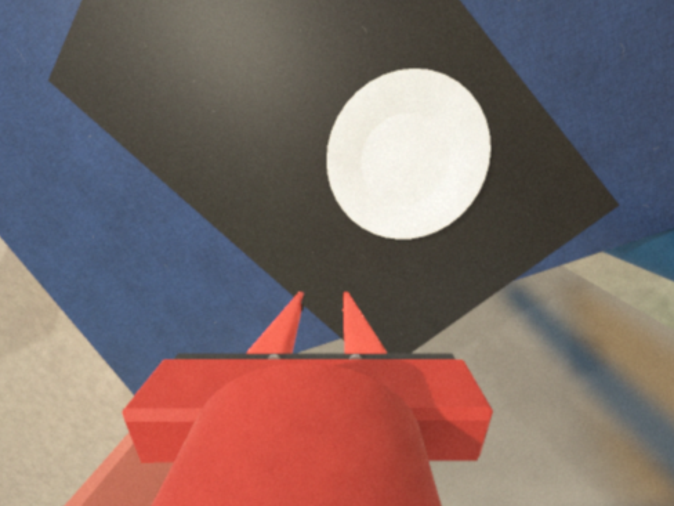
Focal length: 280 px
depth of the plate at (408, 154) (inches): 13.4
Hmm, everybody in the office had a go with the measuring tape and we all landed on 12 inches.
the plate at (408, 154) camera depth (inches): 12
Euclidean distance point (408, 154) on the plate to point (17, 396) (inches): 99.8
